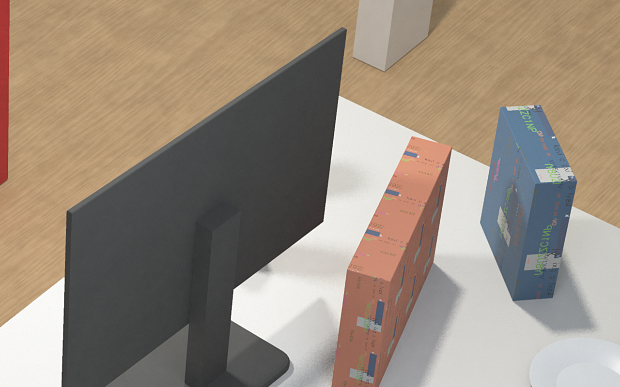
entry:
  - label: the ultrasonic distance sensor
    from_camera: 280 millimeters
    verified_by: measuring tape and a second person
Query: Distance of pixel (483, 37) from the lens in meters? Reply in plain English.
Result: Estimated at 4.93 m.
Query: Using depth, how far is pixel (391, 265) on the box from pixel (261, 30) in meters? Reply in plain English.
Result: Around 2.09 m, point to point.
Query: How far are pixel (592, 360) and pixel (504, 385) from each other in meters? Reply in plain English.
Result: roughly 0.13 m
